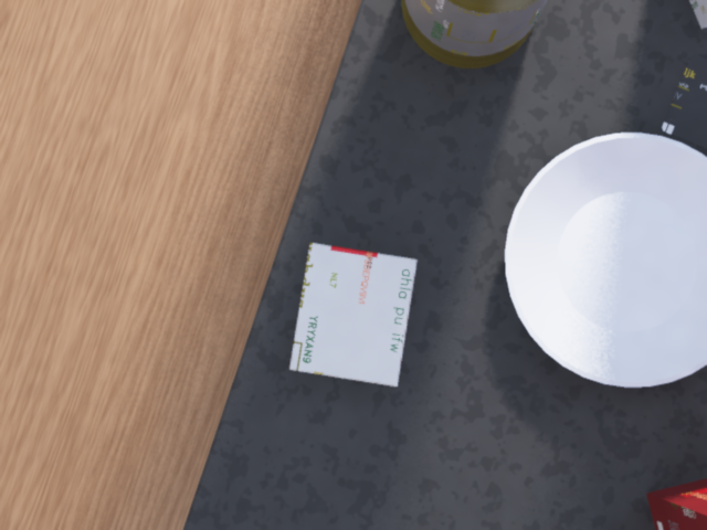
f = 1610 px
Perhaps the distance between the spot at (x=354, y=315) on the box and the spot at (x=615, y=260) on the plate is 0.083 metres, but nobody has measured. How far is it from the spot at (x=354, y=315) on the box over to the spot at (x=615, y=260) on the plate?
0.172 metres
